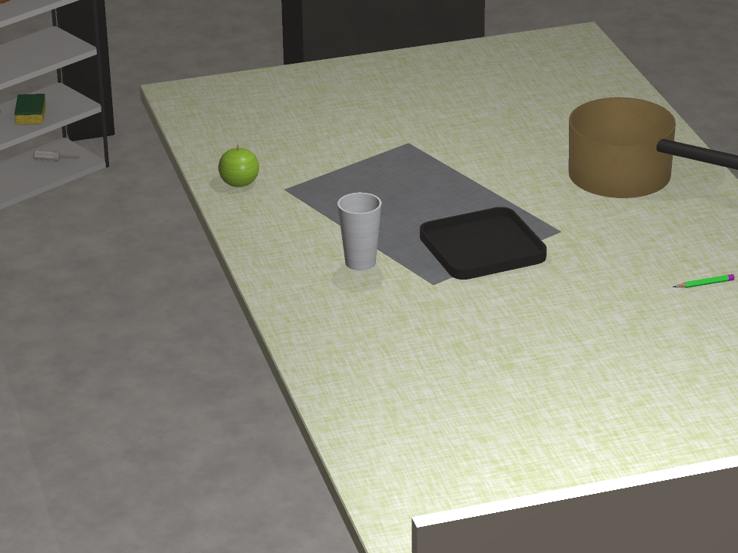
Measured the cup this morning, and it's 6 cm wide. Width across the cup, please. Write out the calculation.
True span ≈ 6.0 cm, as given
So the width is 6.0 cm.
